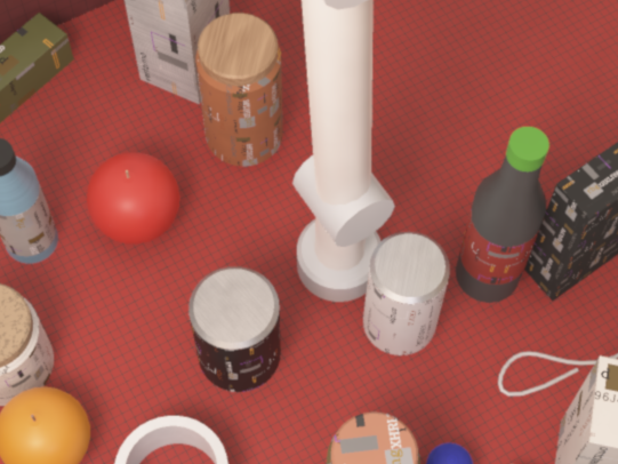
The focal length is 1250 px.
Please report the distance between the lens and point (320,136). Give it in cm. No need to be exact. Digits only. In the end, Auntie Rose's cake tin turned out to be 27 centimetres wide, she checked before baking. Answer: 92
